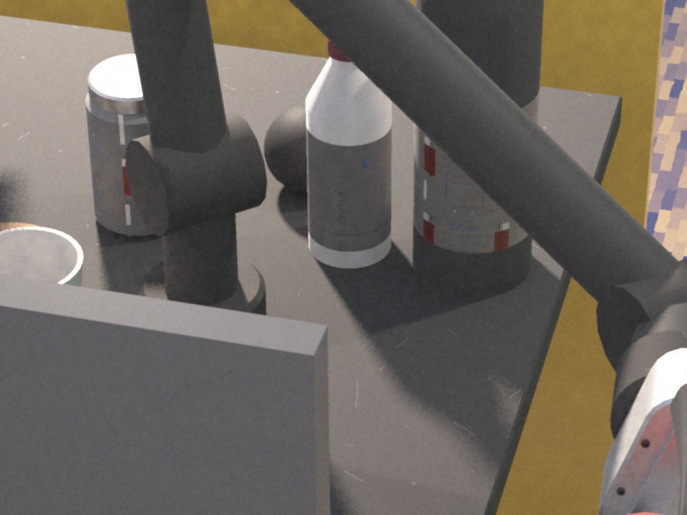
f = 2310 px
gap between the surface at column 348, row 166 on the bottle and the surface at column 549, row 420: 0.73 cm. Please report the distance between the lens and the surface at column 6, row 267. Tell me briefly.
Somewhere near 1.57 m.

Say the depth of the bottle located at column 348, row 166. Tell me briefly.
1.66 m or so.

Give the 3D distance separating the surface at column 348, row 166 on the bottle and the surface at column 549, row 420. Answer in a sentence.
0.73 cm can't be right. It looks like about 0.73 m.

